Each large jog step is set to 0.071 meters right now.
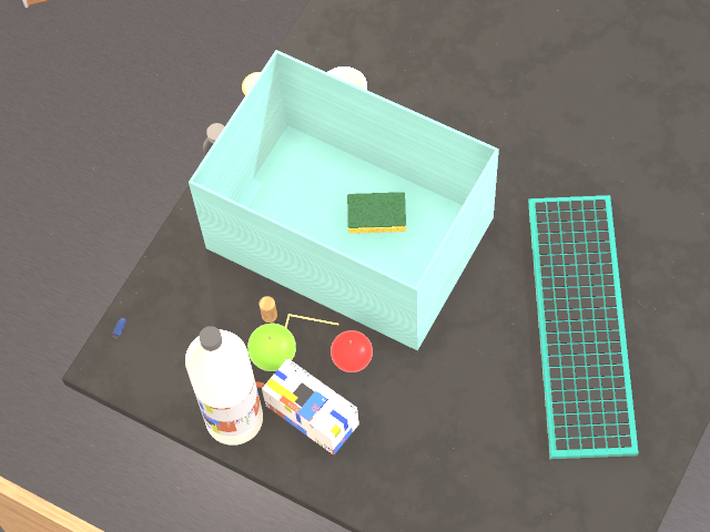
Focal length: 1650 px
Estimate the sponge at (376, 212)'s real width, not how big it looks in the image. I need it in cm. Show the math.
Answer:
Distance from the camera ≈ 261.0 cm
Endpoints: (375, 193), (377, 231)
Apparent span = √((377 − 375)² + (231 − 193)²) = 38 px
Physical span = distance from the camera × apparent span / focal length = 261.0 × 38 / 1650 = 6.0 cm
